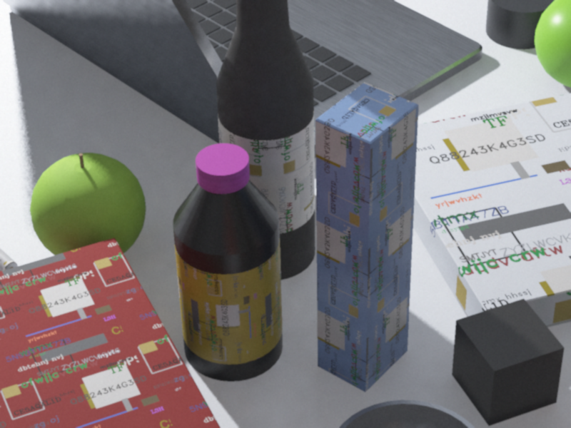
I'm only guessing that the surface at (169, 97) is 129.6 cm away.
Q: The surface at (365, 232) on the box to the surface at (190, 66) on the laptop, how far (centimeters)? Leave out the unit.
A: 22.6
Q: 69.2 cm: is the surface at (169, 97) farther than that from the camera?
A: Yes.
